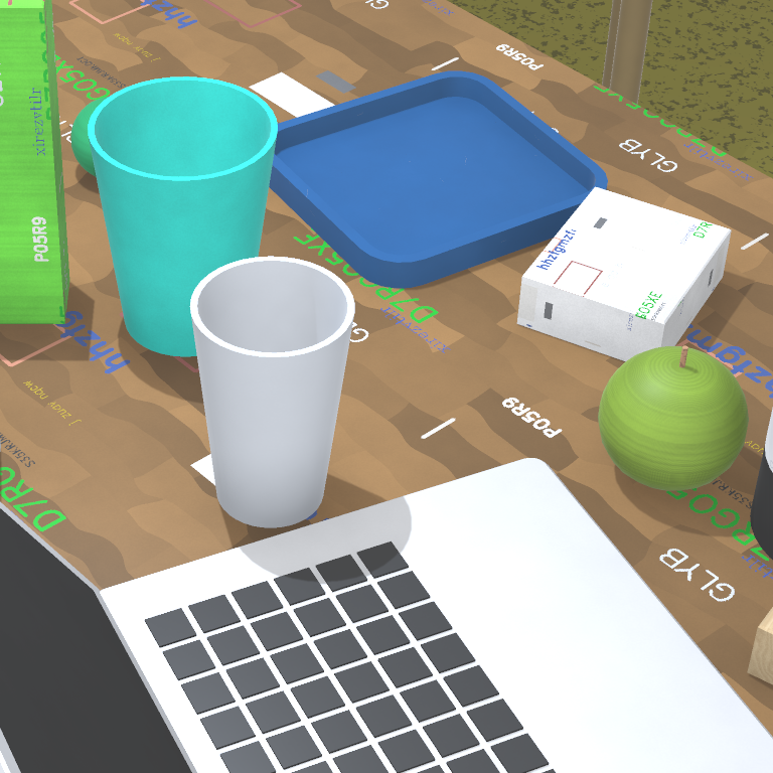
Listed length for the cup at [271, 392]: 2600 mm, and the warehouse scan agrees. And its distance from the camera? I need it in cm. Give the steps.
2600 mm can't be right, so I'll go by the picture.
Physical size ≈ 11.6 cm
Edges: (237, 520), (280, 257)
Size in the image = √((280 − 237)² + (520 − 257)²) = 266 px
Focal length ≈ 2090 px
Depth = focal length × physical size / size in the image = 2090 × 11.6 / 266 = 91.1 cm
